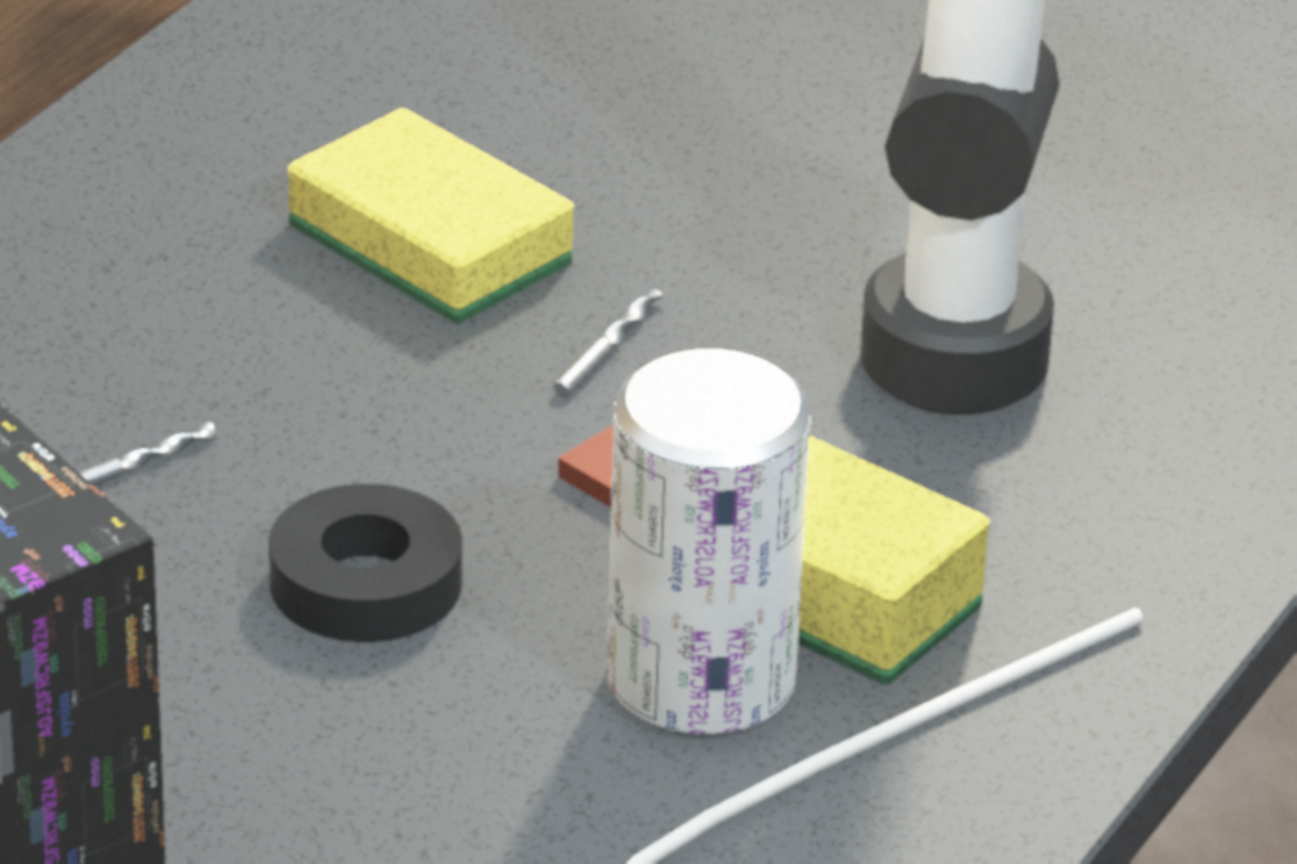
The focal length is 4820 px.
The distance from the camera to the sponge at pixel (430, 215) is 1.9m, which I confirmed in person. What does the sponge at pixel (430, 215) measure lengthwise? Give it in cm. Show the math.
Distance from the camera ≈ 190.0 cm (as stated)
Edge pixels: (315, 152), (542, 279)
Size in pixels = sqrt((542 - 315)^2 + (279 - 152)^2) = 260 px
Physical size = distance from the camera * size in pixels / focal length = 190.0 * 260 / 4820 = 10.2 cm
